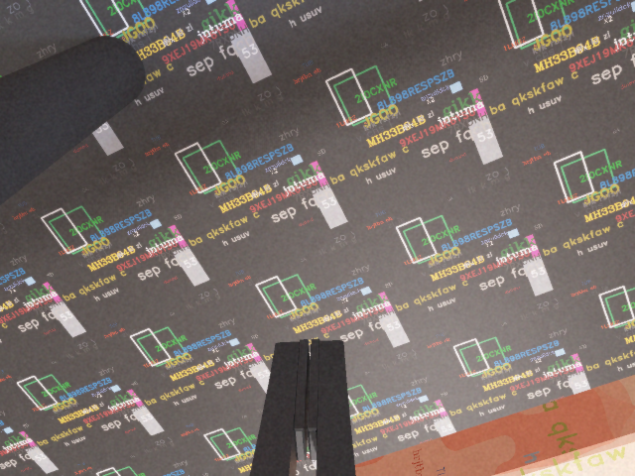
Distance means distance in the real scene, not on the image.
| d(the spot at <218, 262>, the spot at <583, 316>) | 56.5 centimetres |
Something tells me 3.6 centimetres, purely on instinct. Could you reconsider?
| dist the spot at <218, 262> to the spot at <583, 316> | 56.5 centimetres |
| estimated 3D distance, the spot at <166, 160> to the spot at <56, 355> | 41 centimetres |
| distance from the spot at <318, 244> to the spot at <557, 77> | 39.3 centimetres |
